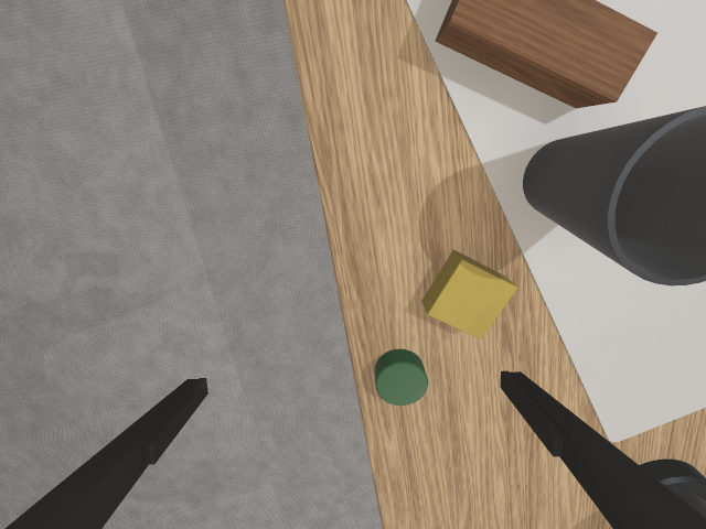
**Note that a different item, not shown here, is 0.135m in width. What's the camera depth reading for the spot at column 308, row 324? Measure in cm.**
109.1 centimeters

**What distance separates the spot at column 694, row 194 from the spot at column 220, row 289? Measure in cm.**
104.9 centimeters

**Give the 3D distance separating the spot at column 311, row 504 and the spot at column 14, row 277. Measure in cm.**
124.8 centimeters

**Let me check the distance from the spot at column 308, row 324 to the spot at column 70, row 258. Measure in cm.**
71.8 centimeters

